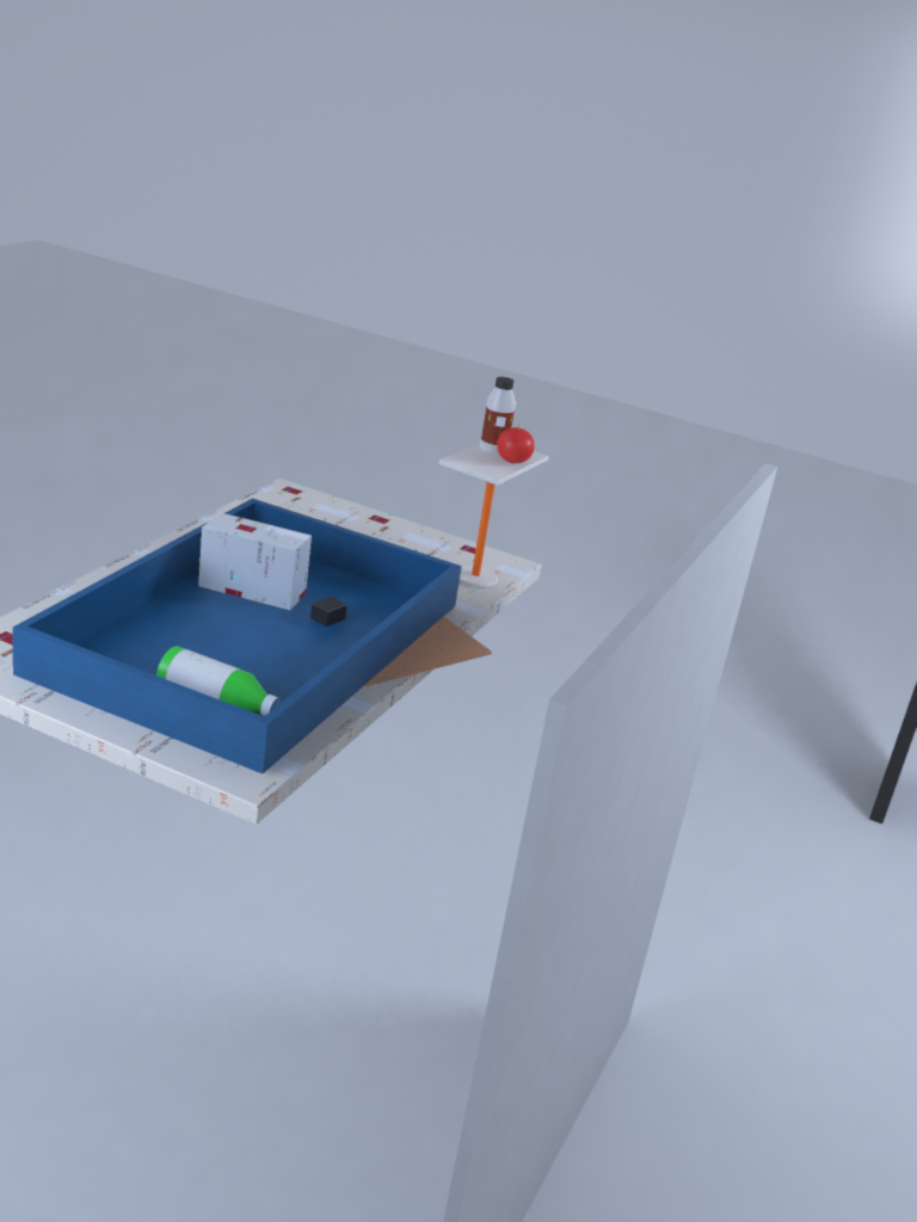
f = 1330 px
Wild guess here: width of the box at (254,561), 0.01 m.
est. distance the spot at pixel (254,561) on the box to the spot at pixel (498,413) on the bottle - 0.47 m
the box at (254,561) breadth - 0.12 m
